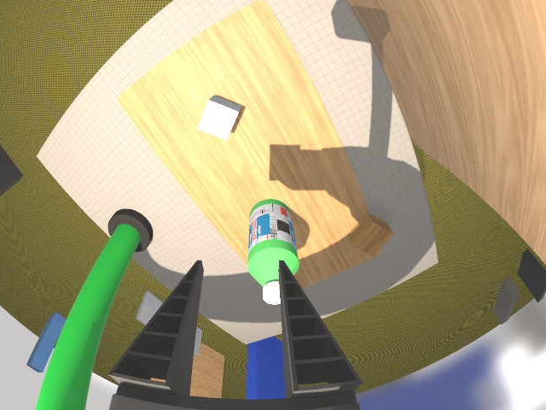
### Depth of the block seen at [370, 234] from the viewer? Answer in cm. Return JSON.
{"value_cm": 43.5}

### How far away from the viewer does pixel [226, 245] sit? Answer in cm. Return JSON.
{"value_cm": 47.9}

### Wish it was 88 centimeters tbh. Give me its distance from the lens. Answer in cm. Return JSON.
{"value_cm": 47.9}

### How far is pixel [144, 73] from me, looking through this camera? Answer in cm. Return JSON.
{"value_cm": 30.5}

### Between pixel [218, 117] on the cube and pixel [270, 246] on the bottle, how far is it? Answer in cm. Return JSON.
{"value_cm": 17.6}

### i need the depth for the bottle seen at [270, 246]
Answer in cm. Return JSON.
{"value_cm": 32.8}

